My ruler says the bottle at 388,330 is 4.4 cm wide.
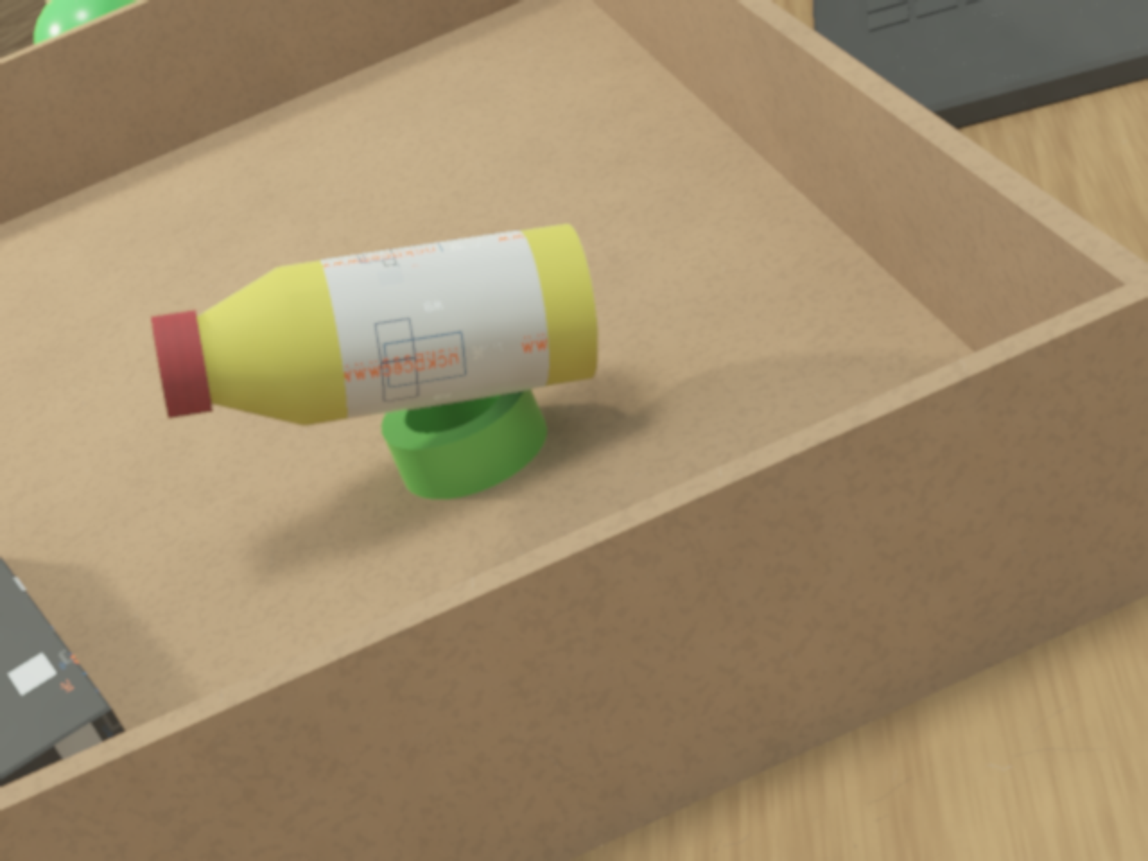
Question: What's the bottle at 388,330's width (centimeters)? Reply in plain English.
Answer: Edge to edge, the bottle at 388,330 spans 4.4 cm.

